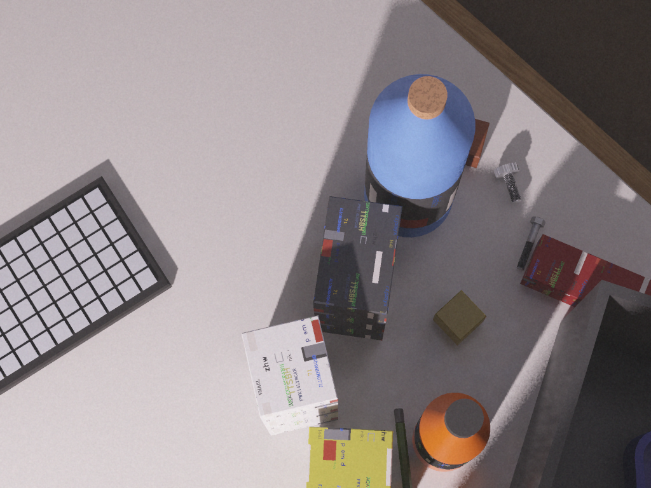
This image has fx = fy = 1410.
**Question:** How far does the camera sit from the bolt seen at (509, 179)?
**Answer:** 138 centimeters

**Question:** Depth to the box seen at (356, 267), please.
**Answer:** 122 centimeters

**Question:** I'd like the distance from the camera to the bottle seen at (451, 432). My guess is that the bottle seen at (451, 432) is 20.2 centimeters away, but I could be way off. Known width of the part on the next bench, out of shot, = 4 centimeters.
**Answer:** 112.5 centimeters

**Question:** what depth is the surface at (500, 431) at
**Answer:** 134.4 centimeters

